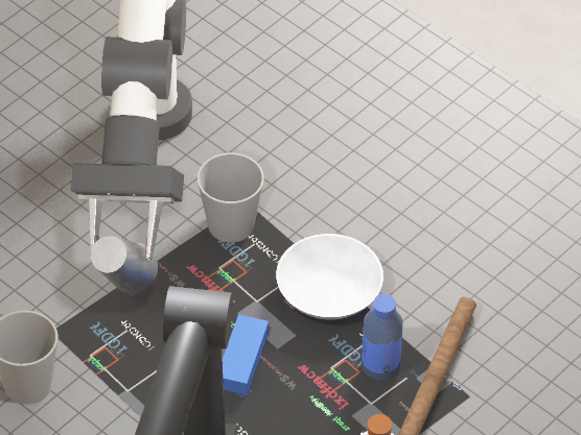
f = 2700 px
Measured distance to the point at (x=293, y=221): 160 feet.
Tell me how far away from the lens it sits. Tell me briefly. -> About 12.3 feet, going by the photo. Is 160 feet a typo?
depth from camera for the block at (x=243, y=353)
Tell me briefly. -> It's 11.7 feet away.
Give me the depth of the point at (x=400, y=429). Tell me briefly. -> It's about 11.5 feet away.
